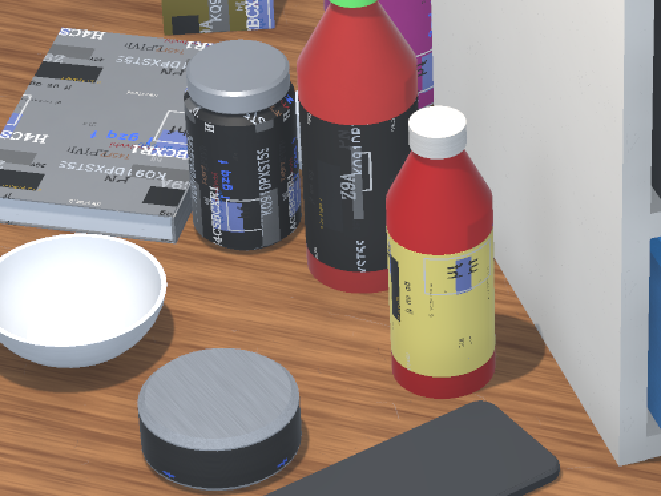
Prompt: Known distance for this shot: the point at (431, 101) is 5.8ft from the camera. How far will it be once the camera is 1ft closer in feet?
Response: 4.8ft

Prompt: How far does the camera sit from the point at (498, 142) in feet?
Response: 5.3ft

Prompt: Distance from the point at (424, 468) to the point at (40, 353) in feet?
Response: 0.6ft

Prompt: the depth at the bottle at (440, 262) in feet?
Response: 5ft

